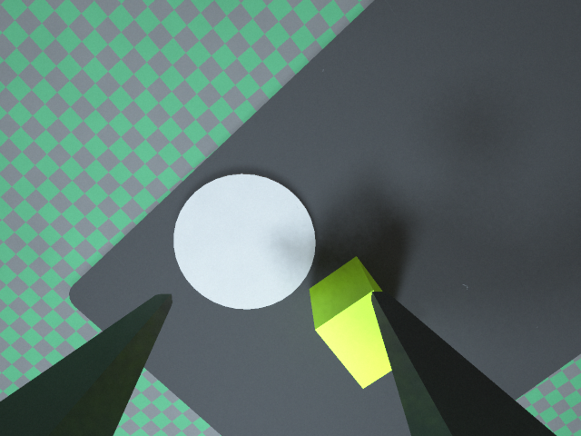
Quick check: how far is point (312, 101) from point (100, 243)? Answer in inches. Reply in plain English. From point (312, 101) to point (100, 243) it is 6.8 inches.
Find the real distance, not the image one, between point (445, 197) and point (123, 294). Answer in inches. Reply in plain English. Between point (445, 197) and point (123, 294), the distance is 9.2 inches.
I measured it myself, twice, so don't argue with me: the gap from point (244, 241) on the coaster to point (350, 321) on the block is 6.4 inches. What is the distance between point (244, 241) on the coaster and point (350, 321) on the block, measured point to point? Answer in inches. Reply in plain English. A string stretched from point (244, 241) on the coaster to point (350, 321) on the block would measure 6.4 inches.
